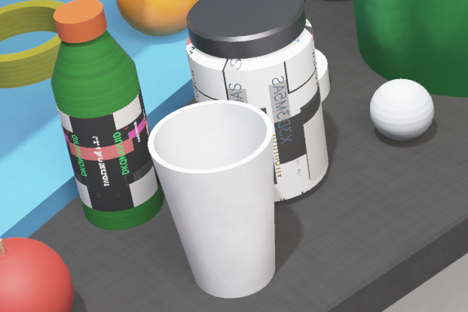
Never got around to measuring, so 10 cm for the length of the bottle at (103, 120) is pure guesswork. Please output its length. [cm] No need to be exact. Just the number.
15
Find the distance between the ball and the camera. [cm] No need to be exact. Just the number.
68
